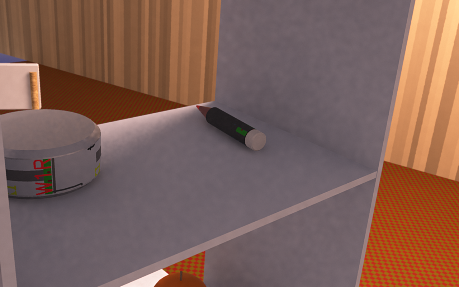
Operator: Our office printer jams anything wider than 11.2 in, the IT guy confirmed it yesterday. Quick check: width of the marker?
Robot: about 0.6 in
